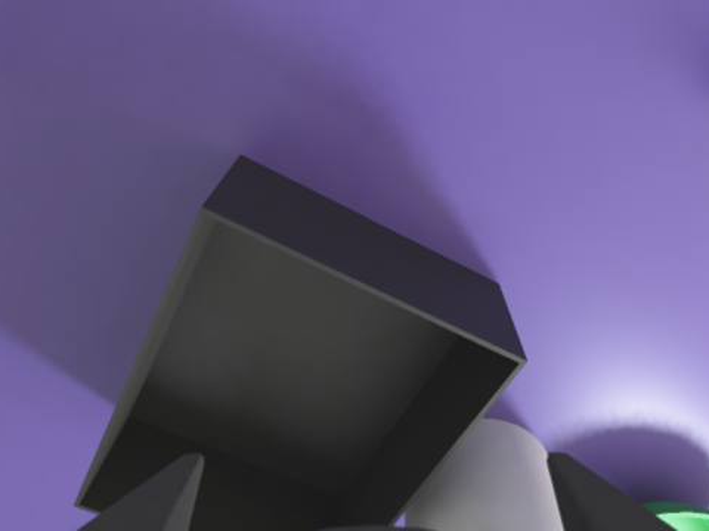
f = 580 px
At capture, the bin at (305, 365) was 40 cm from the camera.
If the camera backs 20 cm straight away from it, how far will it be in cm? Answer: That comes to 60 cm.
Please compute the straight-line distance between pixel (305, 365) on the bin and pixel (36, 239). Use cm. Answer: Straight line: 18.7 cm.
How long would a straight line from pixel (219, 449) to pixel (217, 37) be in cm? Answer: It comes to 29 cm.
